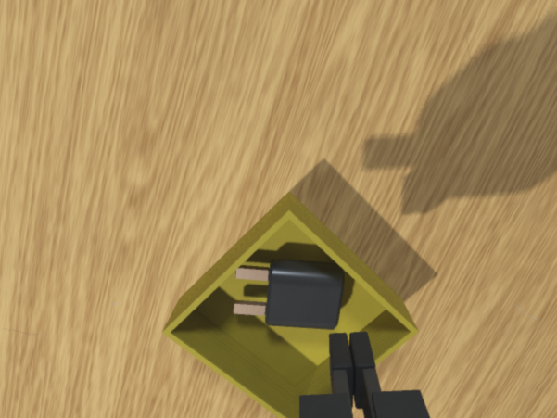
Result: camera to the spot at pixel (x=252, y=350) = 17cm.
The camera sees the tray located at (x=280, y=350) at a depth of 17cm.
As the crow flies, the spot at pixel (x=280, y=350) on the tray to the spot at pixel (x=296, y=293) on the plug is 4.1cm.
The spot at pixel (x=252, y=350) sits 17cm from the camera.
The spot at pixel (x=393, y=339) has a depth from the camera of 14.5cm.
